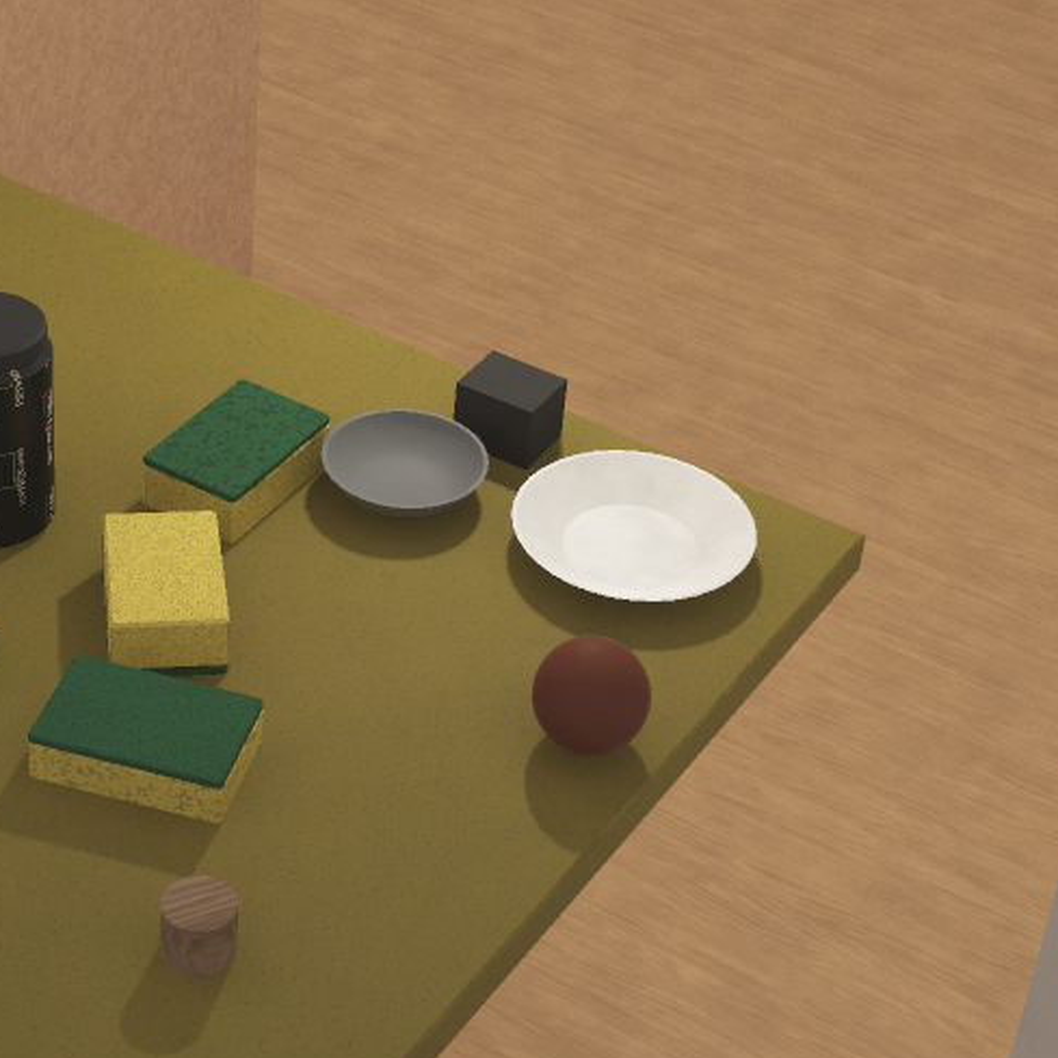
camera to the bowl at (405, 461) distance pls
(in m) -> 1.72 meters.
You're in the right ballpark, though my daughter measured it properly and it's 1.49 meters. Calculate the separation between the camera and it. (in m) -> 1.49 meters.
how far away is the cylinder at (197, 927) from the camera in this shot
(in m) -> 1.16 meters.
